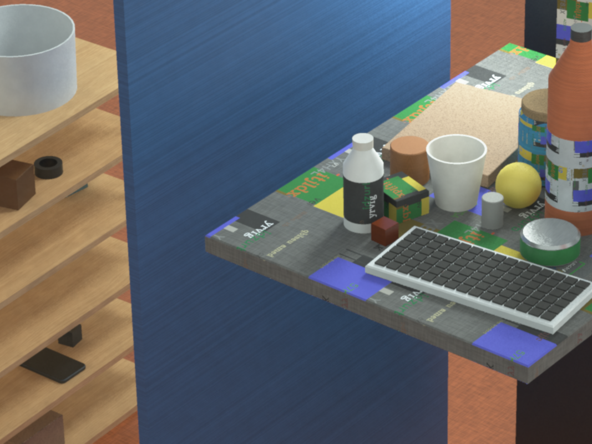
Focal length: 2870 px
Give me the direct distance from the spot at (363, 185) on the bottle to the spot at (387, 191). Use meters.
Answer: Somewhere around 0.08 m.
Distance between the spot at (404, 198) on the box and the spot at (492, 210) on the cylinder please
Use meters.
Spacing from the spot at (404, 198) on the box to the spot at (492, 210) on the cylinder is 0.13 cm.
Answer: I think there's been a mix-up: it looks like 0.13 m, not 0.13 cm.
